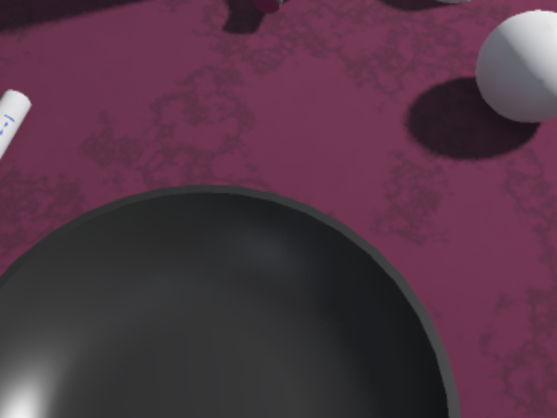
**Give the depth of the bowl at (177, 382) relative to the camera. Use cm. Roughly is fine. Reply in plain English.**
Around 19 cm.

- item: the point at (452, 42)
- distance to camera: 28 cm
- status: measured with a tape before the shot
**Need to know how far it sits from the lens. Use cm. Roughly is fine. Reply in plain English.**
From what you told me, 28 cm.

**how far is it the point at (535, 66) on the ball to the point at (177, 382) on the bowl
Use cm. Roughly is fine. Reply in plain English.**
Straight line: 16 cm.

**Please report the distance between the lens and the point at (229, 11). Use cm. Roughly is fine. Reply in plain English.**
29 cm.

